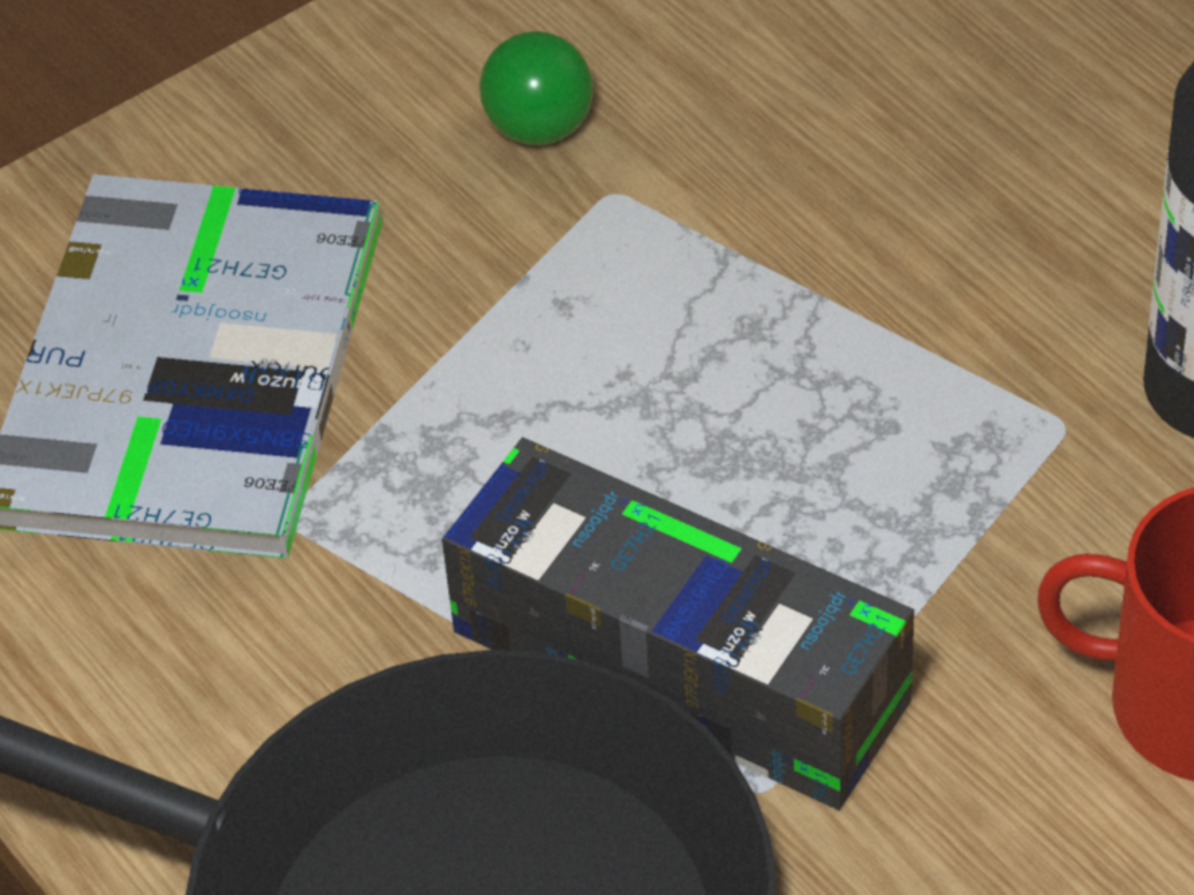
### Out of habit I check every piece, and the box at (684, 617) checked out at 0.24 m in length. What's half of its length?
0.12 m

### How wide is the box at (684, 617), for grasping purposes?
0.09 m

